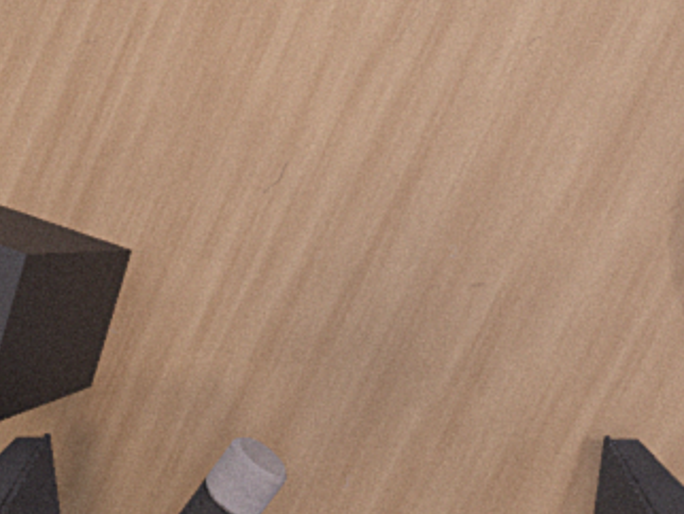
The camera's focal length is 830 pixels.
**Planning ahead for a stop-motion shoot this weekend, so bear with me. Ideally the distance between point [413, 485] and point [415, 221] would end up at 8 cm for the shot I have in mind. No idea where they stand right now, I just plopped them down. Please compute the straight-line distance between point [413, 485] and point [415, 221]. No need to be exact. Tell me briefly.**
5 cm or so.

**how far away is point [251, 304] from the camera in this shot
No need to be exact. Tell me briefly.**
Roughly 17 cm from the viewpoint.

